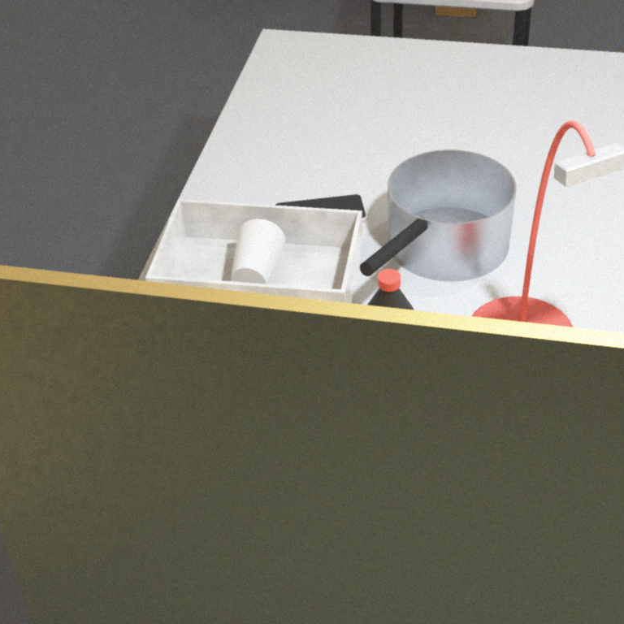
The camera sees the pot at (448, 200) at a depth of 1.95 m.
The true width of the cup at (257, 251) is 0.07 m.
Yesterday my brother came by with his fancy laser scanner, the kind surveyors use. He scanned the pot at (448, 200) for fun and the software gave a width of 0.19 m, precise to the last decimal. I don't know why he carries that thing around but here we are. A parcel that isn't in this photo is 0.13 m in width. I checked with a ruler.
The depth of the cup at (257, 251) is 1.78 m.
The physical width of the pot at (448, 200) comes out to 0.19 m.
